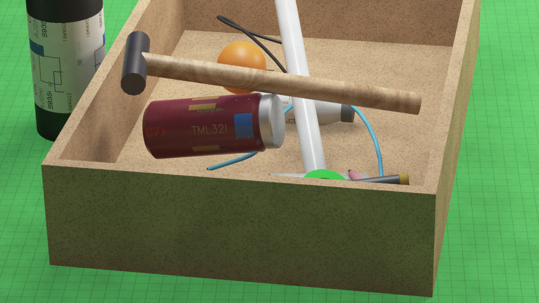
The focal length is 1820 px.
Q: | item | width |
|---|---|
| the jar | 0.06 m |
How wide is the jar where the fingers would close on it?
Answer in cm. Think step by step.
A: Real span ≈ 6.0 cm, as given
Answer: 6.0 cm
